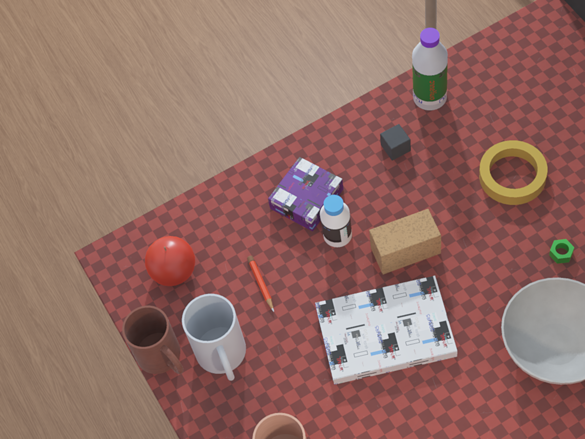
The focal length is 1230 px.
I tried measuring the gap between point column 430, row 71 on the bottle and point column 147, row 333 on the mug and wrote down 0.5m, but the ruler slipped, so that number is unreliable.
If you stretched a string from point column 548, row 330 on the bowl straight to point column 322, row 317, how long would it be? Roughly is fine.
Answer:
0.3m.
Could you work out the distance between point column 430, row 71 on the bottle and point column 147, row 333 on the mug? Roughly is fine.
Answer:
0.6m.
